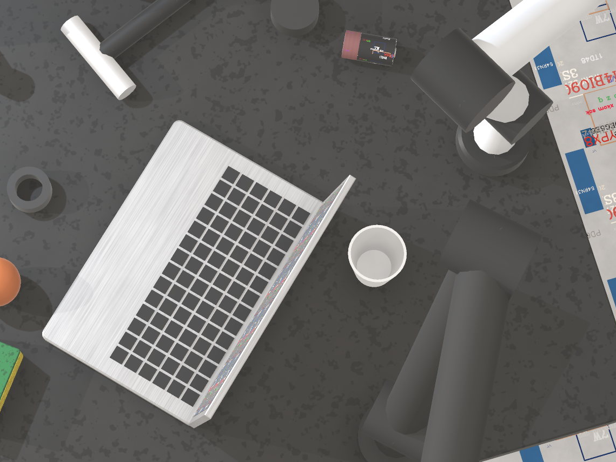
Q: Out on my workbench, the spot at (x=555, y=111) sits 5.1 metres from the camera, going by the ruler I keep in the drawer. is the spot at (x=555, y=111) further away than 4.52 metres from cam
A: Yes.
